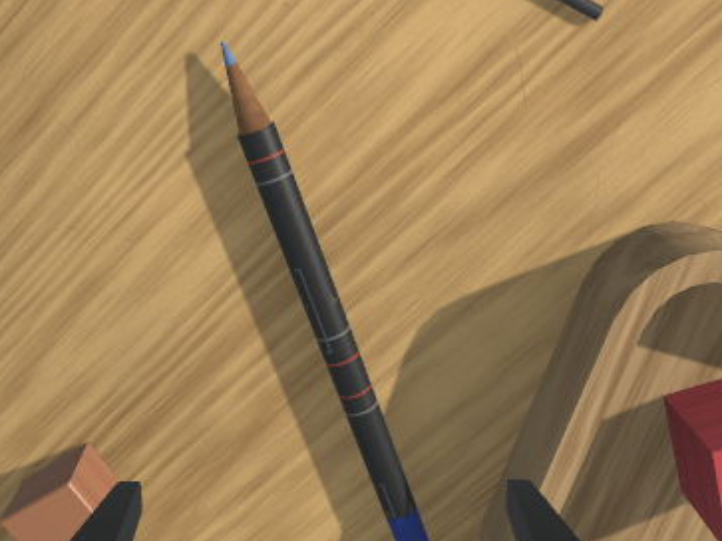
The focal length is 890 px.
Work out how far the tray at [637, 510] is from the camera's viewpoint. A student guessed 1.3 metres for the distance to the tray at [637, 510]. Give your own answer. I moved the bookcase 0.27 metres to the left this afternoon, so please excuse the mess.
about 0.254 metres
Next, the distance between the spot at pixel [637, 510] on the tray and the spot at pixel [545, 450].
about 0.049 metres
